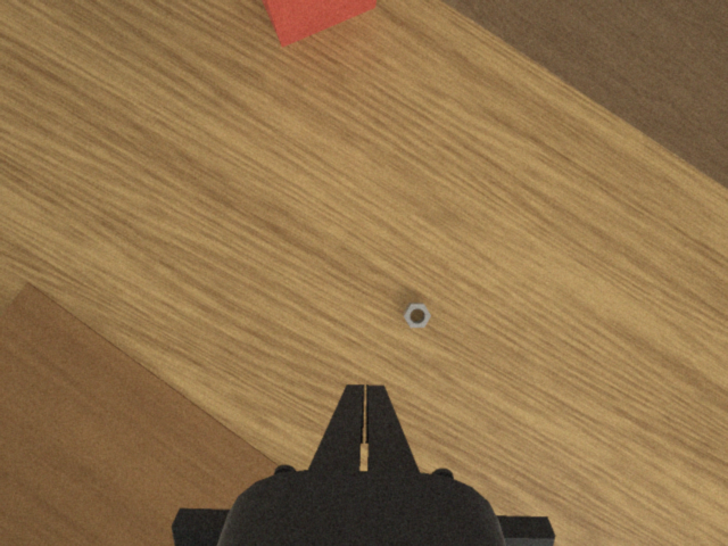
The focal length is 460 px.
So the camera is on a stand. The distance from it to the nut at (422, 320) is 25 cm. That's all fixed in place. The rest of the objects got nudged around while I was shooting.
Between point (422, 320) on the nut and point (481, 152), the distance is 10 cm.
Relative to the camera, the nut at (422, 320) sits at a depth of 25 cm.
